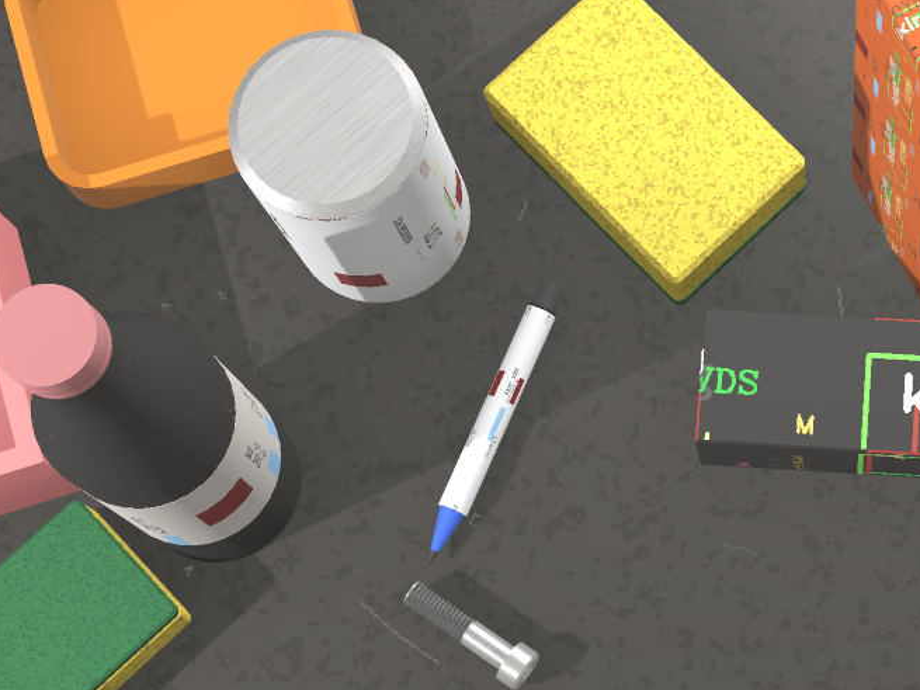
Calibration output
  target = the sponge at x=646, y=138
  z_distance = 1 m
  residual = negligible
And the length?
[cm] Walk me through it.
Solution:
Distance ≈ 100.0 cm, as given
Edges: (544, 34), (750, 241)
Apparent size = √((750 - 544)² + (241 - 34)²) = 292 px
Focal length ≈ 2750 px
Actual size = distance × apparent size / focal length = 100.0 × 292 / 2750 = 10.6 cm
